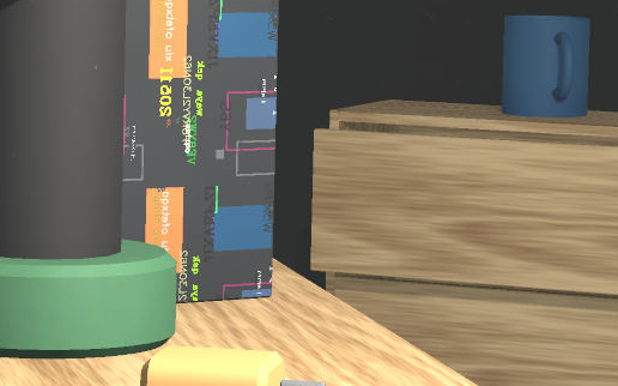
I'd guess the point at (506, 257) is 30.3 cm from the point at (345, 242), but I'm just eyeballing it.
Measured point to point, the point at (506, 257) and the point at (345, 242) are 15.2 cm apart.
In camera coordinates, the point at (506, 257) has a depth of 280.5 cm.
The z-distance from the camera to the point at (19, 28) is 118 cm.
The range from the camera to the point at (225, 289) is 134.1 cm.
